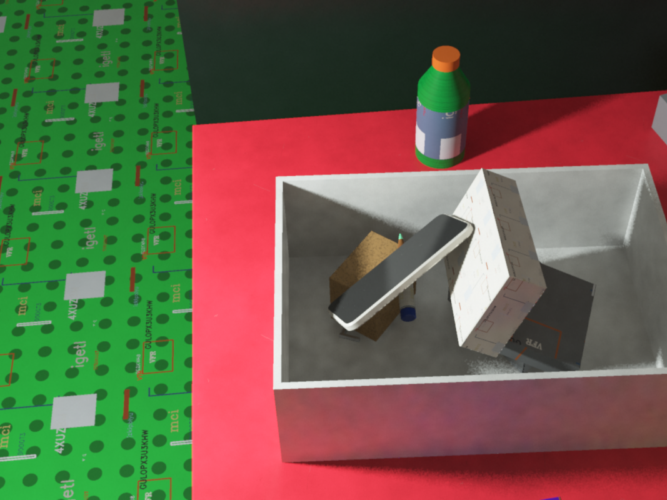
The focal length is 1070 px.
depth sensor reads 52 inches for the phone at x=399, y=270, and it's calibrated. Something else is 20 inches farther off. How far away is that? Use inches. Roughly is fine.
That comes to 72 inches.
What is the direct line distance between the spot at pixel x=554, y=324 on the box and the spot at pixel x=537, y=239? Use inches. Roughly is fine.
I get 11 inches.
